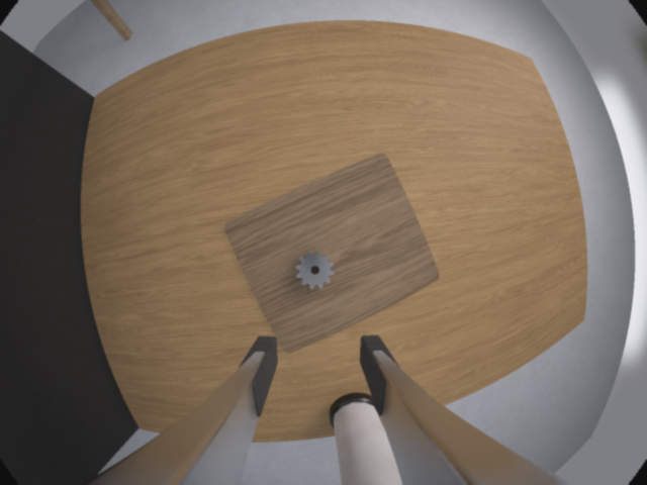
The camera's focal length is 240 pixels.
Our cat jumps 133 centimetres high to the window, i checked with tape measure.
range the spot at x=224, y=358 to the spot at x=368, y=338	35 centimetres
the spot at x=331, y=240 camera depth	36 centimetres
